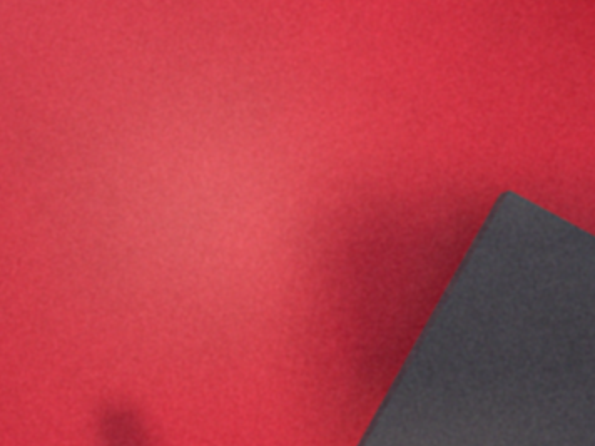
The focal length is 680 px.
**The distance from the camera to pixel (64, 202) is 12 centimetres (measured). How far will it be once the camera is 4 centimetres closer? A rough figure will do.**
8 centimetres

